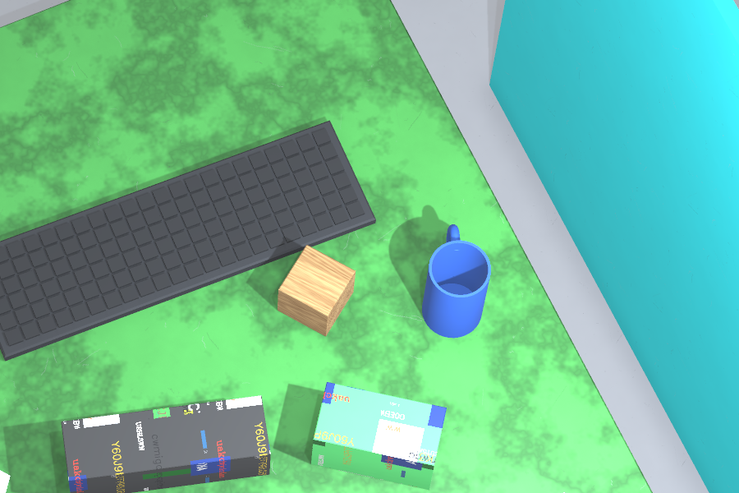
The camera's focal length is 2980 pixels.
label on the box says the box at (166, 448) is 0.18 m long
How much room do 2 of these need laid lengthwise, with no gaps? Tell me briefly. Going by the figure you gave, it's 0.36 m.
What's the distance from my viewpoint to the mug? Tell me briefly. The mug has a depth from the camera of 2.76 m.
